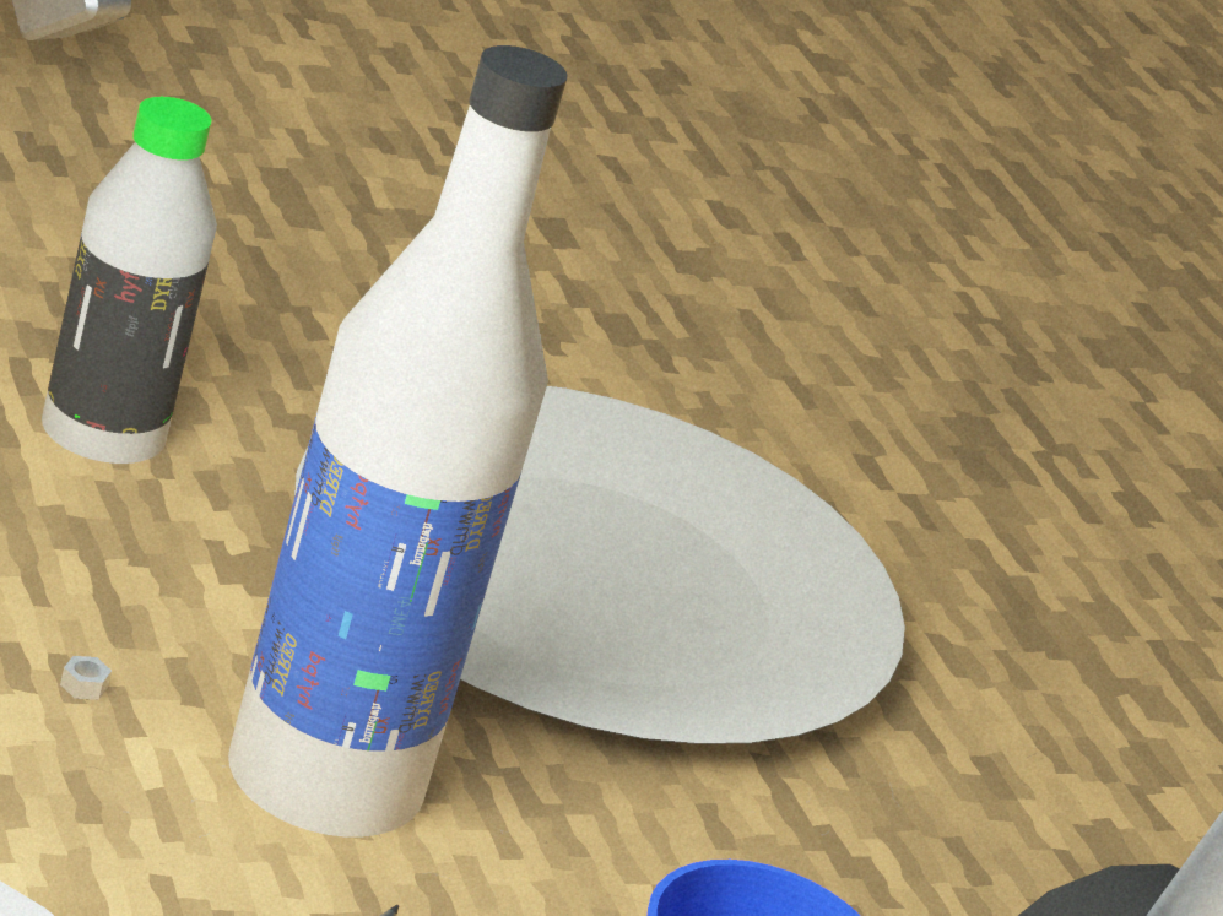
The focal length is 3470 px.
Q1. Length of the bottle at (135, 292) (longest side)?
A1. 0.16 meters

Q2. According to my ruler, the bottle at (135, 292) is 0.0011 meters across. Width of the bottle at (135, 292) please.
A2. It looks closer to 0.05 meters, so I'd double-check that 0.0011 meters.

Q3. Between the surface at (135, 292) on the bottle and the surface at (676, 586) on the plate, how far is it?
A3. 0.26 meters

